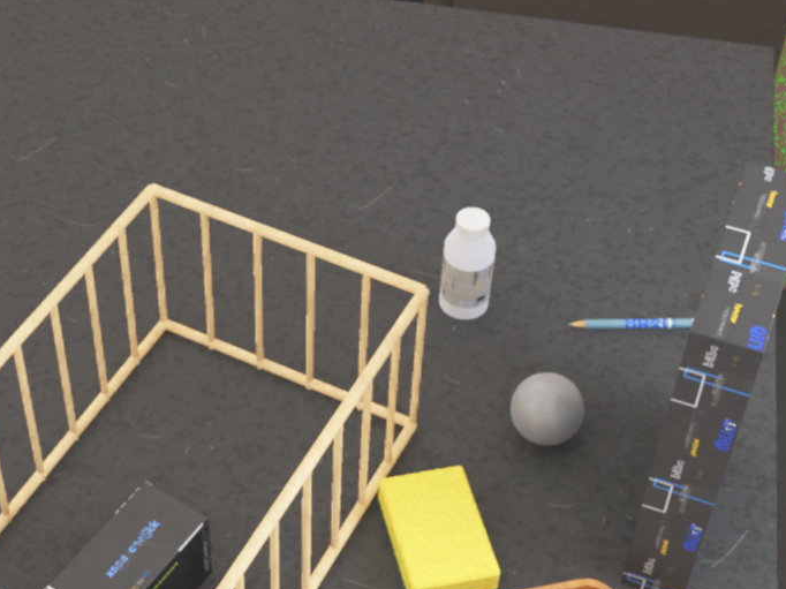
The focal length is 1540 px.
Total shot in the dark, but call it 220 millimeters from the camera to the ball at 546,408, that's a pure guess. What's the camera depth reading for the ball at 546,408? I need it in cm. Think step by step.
True size ≈ 6.2 cm
Endpoints: (511, 408), (583, 408)
Apparent size = 583 − 511 = 72 px
Depth = focal length × true size / apparent size = 1540 × 6.2 / 72 = 132.6 cm
